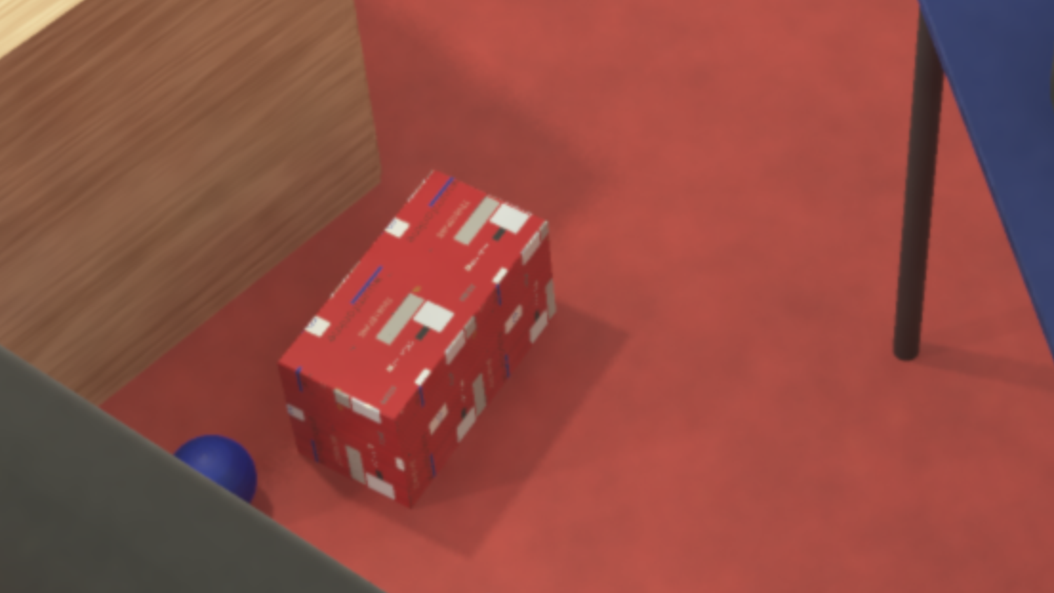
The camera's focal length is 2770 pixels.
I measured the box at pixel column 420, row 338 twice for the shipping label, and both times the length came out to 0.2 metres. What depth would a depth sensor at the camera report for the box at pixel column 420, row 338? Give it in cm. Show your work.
Physical size: about 20.0 cm (your figure)
Opposite edges: (323, 464), (514, 207)
Apparent size = sqrt((514 - 323)^2 + (464 - 207)^2) = 320 px
Depth = focal length * physical size / apparent size = 2770 * 20.0 / 320 = 173.1 cm
